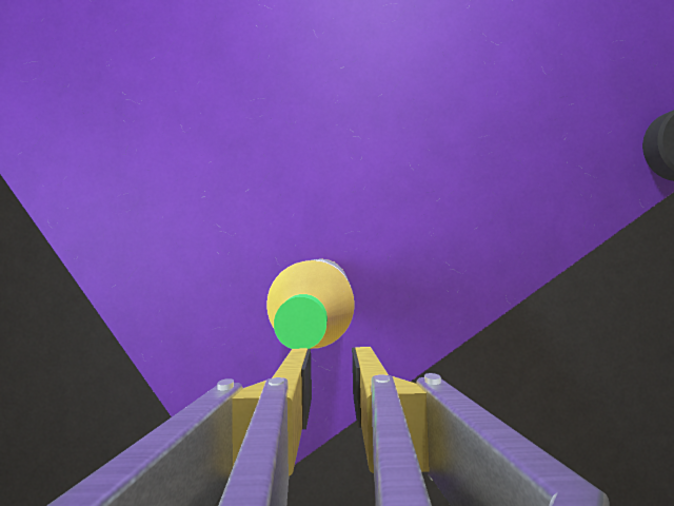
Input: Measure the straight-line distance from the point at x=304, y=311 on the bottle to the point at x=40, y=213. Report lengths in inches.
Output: approx. 16.7 inches
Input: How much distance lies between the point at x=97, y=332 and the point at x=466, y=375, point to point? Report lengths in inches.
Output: approx. 61.2 inches
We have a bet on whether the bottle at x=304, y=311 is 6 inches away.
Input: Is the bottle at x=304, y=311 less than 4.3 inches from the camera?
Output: nope
